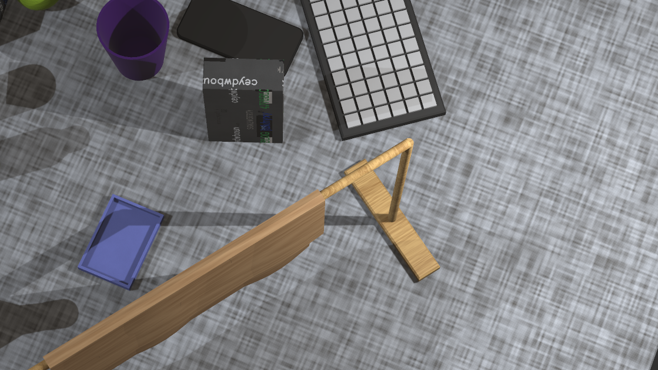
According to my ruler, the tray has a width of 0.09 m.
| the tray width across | 0.09 m. |
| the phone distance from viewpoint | 2.66 m. |
